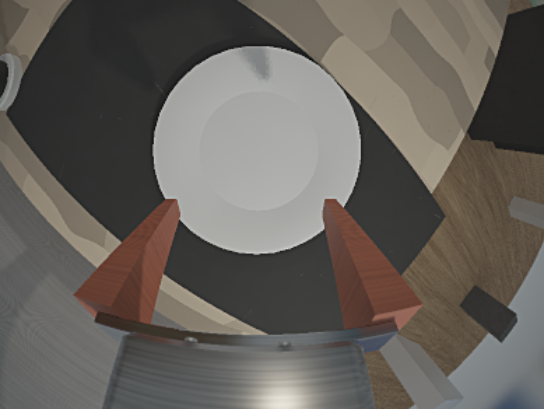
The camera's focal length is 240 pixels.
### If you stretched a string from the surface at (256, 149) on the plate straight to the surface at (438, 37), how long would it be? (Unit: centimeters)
34 cm

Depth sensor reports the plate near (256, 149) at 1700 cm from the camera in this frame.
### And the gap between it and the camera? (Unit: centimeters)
About 25 cm, going by the photo. Is 1700 cm a typo?

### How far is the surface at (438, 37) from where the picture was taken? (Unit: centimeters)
24 cm

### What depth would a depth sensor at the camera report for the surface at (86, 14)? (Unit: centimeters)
17 cm

